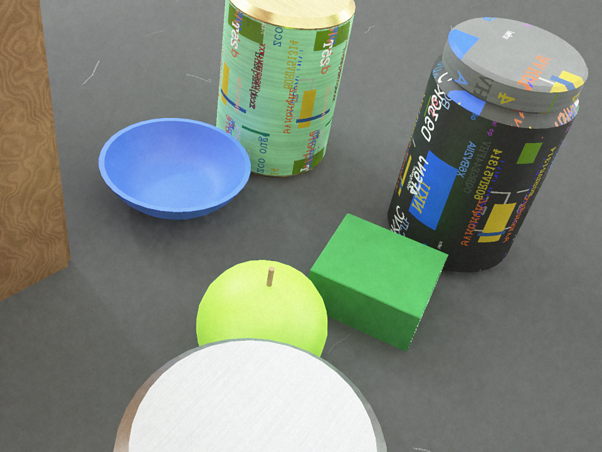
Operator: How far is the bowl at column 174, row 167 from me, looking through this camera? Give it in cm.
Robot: 42.5
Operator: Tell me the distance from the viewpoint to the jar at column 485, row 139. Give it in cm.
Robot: 33.2
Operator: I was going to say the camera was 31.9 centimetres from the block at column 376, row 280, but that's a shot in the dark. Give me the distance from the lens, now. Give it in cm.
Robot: 34.7
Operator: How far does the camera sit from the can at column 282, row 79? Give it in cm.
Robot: 38.5
